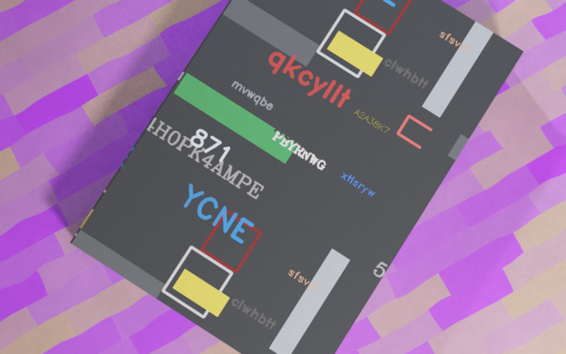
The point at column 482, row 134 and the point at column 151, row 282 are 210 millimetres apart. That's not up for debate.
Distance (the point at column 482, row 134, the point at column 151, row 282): 210 millimetres
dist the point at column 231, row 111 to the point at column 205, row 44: 41 millimetres
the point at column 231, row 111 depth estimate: 602 millimetres
